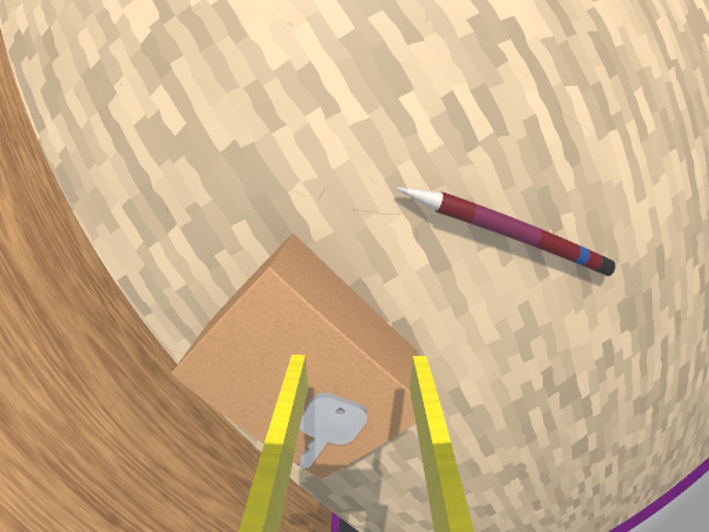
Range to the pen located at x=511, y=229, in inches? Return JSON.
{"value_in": 6.4}

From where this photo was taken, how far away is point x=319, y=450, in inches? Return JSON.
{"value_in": 6}

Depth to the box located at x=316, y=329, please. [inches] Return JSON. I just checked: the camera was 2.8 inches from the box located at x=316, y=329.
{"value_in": 2.8}

